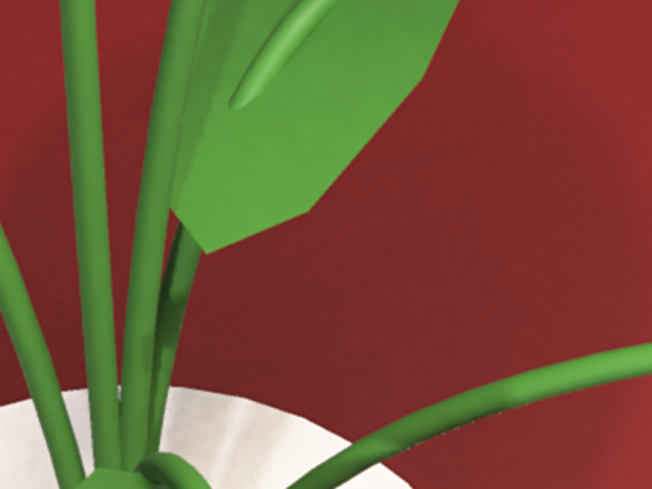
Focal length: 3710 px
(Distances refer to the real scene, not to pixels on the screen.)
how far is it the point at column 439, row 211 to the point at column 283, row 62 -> 0.274 m
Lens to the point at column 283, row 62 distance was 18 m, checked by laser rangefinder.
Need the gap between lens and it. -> I think there's been a mix-up: it looks like 0.466 m, not 18 m.
